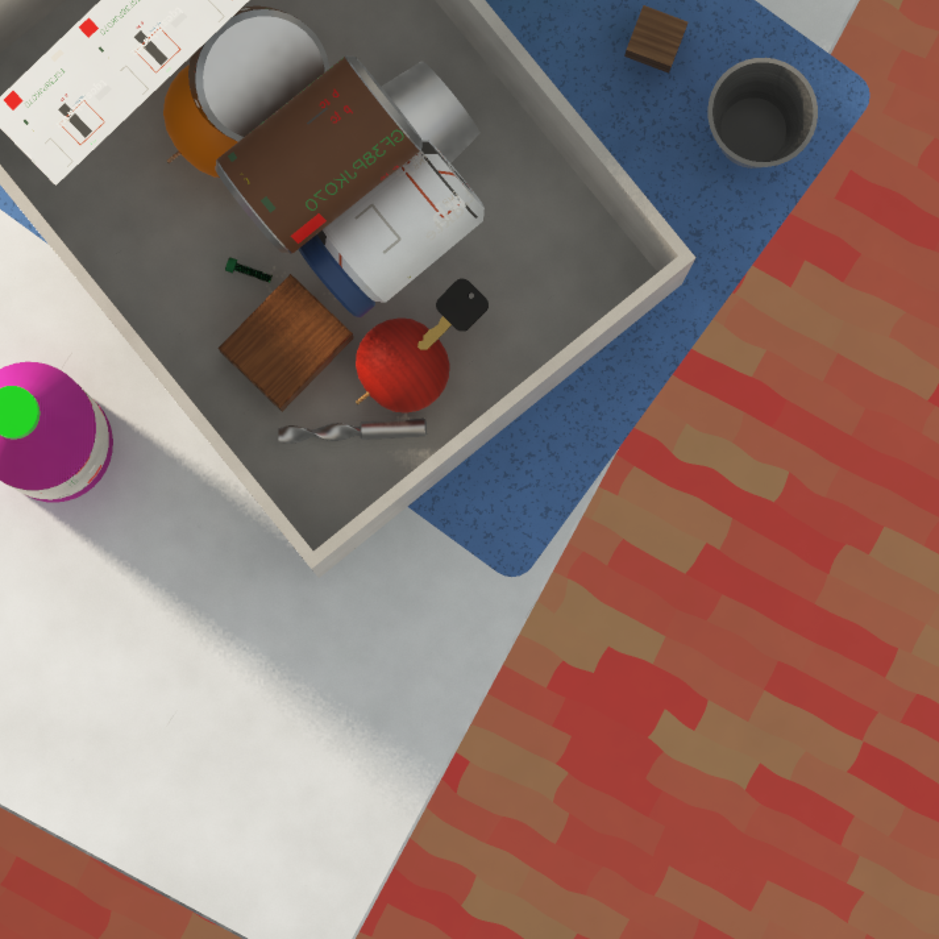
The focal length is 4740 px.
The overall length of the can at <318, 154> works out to 0.1m.
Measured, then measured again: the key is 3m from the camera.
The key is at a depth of 3m.
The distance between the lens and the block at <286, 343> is 3m.
